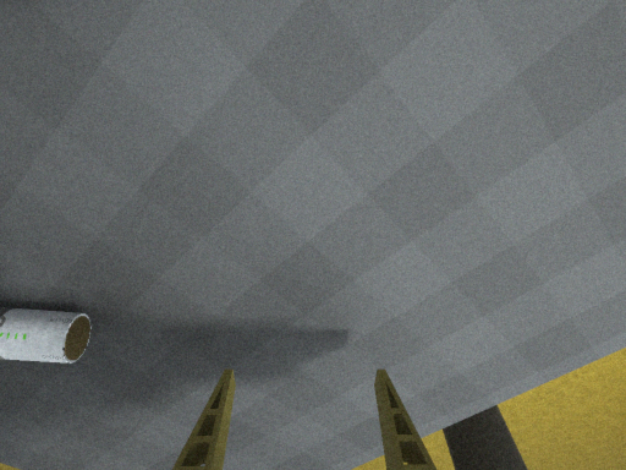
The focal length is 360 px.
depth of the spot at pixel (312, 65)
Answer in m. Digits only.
0.094
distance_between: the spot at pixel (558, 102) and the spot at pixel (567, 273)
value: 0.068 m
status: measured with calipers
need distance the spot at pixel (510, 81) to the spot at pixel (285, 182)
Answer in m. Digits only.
0.069
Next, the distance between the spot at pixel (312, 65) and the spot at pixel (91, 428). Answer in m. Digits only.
0.209
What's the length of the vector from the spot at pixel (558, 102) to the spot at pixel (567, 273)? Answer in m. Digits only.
0.068
